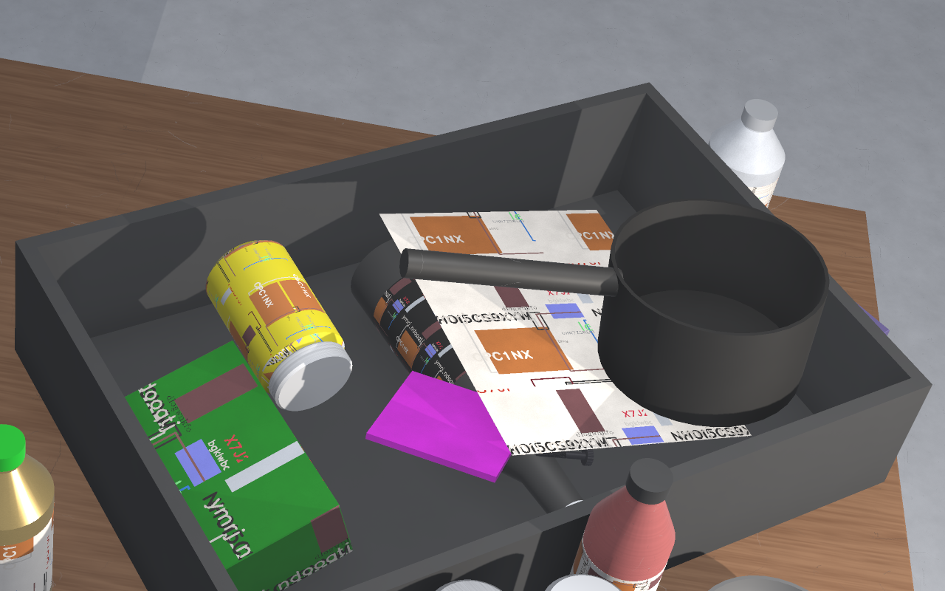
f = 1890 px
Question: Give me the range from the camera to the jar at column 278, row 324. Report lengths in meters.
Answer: around 1.39 meters

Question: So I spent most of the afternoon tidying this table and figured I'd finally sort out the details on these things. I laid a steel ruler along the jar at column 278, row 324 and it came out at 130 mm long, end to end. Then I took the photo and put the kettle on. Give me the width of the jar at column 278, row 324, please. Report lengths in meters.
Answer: around 0.07 meters

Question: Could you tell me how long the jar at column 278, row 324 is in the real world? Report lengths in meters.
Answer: 0.13 meters

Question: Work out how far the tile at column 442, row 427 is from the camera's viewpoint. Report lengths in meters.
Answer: around 1.36 meters

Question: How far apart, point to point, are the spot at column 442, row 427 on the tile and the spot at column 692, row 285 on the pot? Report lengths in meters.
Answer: around 0.28 meters

